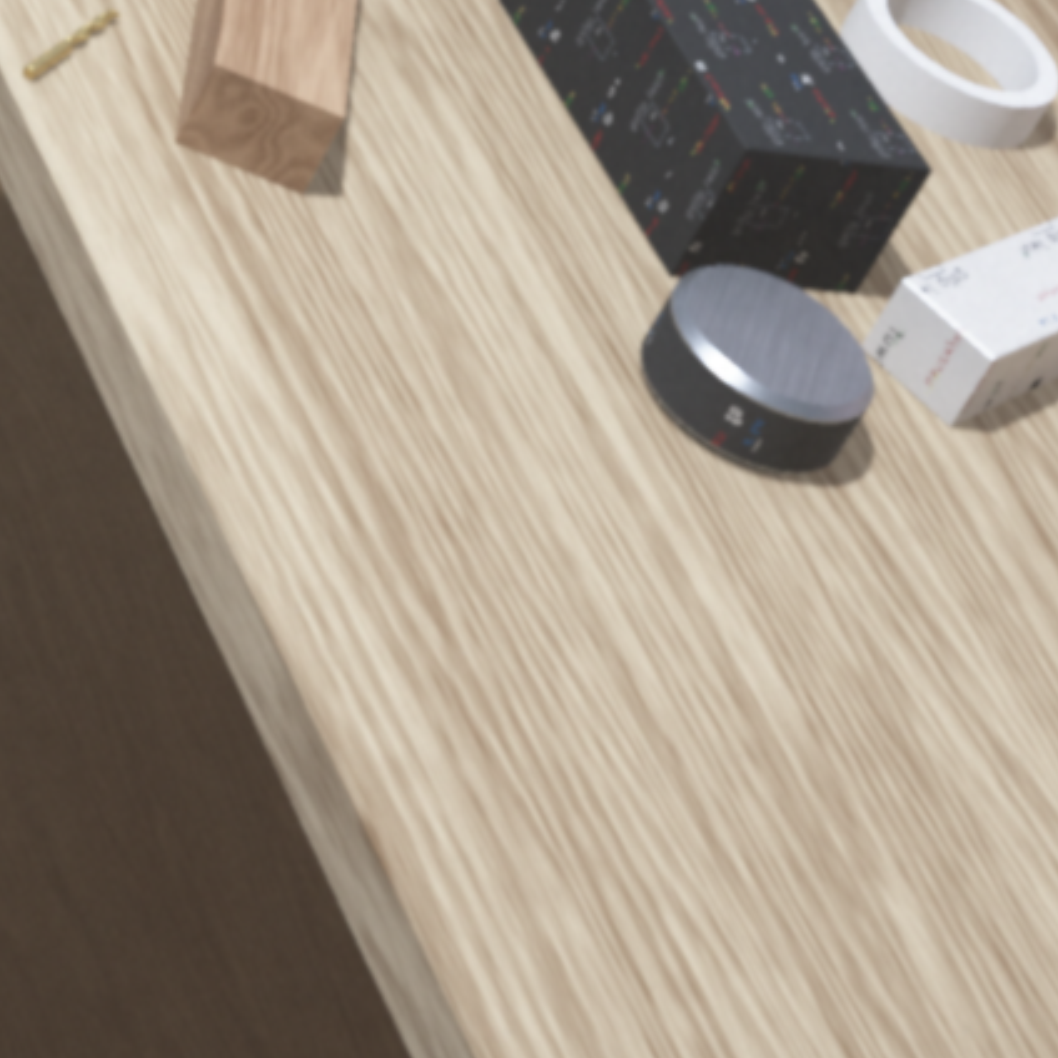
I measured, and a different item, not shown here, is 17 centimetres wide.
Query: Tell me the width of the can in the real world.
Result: roughly 8 centimetres
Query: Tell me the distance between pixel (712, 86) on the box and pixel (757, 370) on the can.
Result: roughly 14 centimetres
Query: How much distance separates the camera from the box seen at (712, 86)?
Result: roughly 182 centimetres
